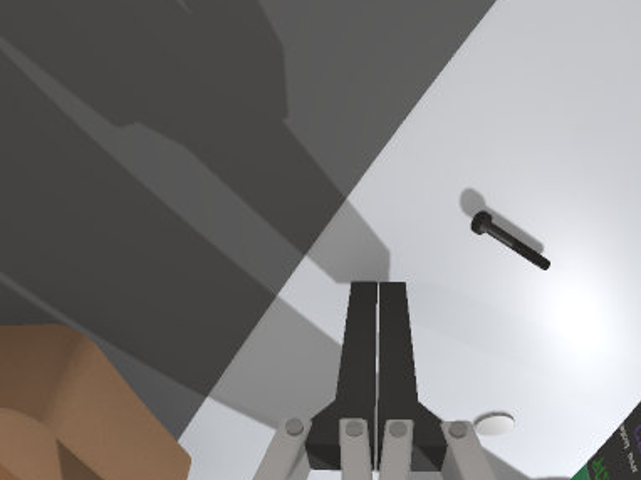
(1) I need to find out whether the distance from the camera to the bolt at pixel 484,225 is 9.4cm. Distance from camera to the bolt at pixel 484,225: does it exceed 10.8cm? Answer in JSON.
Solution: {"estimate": true}
